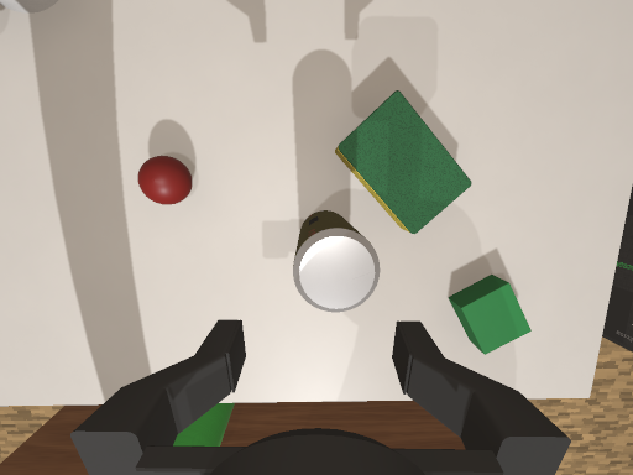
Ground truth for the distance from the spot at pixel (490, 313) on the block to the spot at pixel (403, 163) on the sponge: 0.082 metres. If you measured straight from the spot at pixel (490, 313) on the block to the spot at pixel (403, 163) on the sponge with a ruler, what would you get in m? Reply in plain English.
According to the information above, 0.082 metres.
